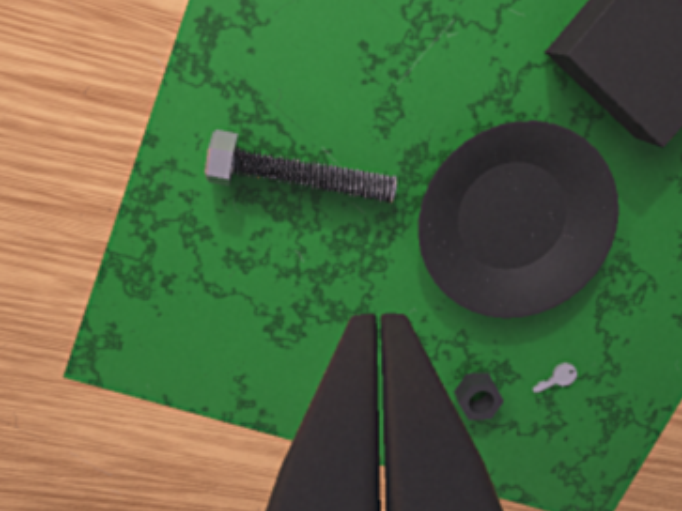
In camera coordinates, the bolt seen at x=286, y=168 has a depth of 412 millimetres.
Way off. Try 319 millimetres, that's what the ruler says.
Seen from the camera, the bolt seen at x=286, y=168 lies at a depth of 319 millimetres.
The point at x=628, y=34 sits 293 millimetres from the camera.
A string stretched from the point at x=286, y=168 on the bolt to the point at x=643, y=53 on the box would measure 188 millimetres.
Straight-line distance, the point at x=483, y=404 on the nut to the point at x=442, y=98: 192 millimetres.
